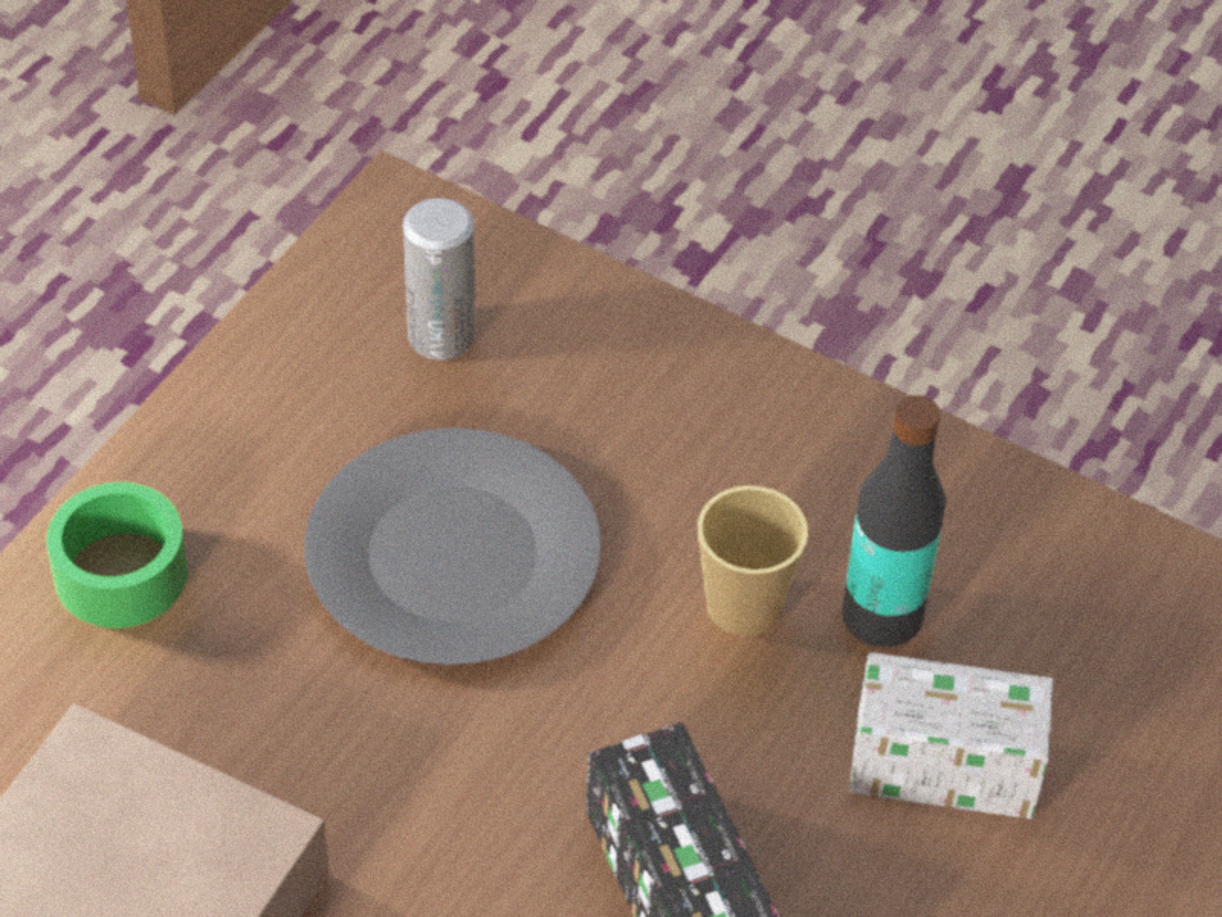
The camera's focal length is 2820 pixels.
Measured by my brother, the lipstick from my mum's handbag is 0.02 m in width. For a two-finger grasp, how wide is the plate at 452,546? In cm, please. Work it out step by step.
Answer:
Depth: about 207.8 cm
Edge pixels: (304, 546), (599, 546)
Span in the image = 599 - 304 = 295 px
Actual span = depth * span in the image / focal length = 207.8 * 295 / 2820 = 21.7 cm
